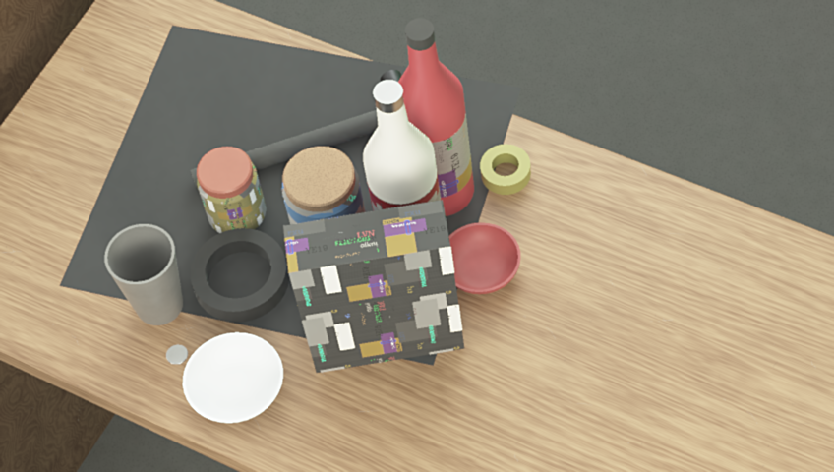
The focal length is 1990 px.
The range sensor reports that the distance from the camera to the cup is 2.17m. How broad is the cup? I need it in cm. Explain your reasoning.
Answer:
Distance from the camera: about 217.0 cm (given)
Edges: (122, 292), (175, 256)
Apparent span = sqrt((175 - 122)^2 + (292 - 256)^2) = 64 px
True span = distance from the camera * apparent span / focal length = 217.0 * 64 / 1990 = 7.0 cm
